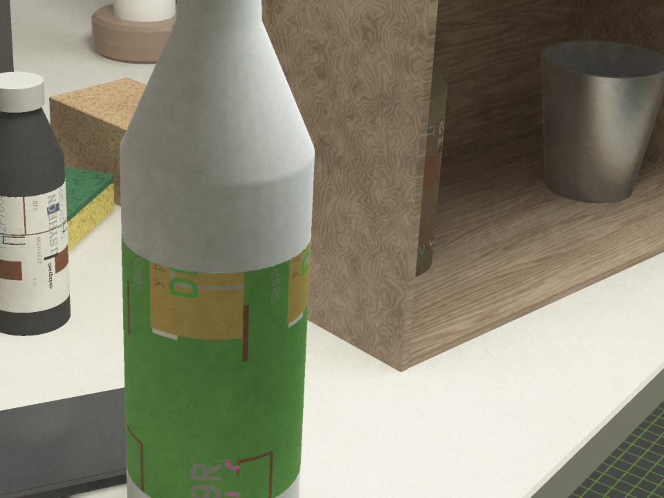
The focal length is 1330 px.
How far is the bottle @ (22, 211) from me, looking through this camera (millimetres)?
722 mm
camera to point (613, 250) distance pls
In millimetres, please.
885 mm
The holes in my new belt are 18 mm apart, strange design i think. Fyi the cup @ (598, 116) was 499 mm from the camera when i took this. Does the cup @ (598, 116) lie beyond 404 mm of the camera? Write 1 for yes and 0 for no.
1
